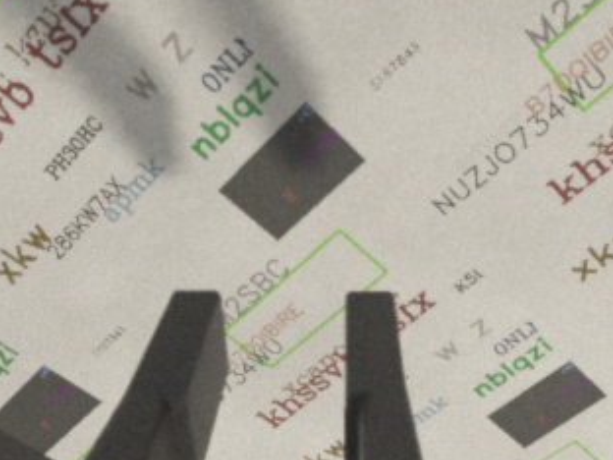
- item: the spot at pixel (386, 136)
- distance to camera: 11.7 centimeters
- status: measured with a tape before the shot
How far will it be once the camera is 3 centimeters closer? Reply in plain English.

That comes to 8.7 centimeters.

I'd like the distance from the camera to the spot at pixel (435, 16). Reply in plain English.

The spot at pixel (435, 16) sits 10.6 centimeters from the camera.

